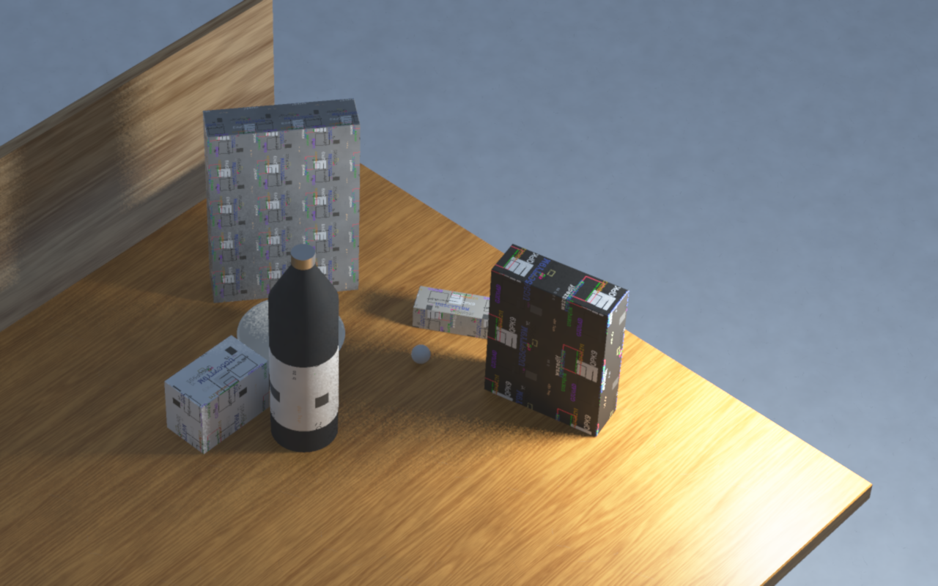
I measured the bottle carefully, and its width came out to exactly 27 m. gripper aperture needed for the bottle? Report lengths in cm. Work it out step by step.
27 m can't be right, so I'll go by the picture.
Distance ≈ 325.6 cm
Edge pixels: (269, 348), (338, 348)
Apparent span = 338 - 269 = 69 px
Focal length ≈ 2600 px
True span = distance × apparent span / focal length = 325.6 × 69 / 2600 = 8.6 cm
